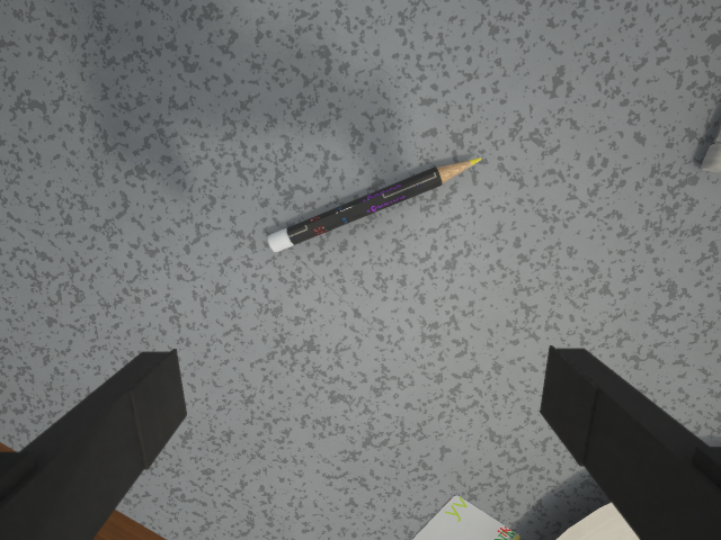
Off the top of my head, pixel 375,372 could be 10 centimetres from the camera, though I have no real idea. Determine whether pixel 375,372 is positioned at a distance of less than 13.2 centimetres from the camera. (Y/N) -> N
